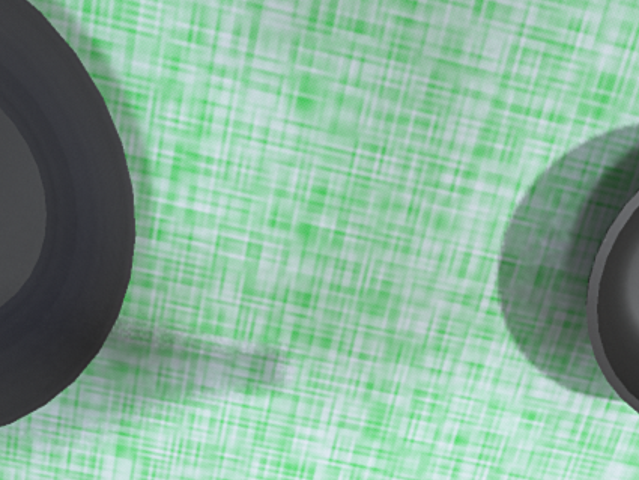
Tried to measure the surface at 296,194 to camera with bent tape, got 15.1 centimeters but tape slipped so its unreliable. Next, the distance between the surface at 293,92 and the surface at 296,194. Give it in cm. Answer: 3.1 centimetres.
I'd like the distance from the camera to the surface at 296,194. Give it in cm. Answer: 19.5 centimetres.
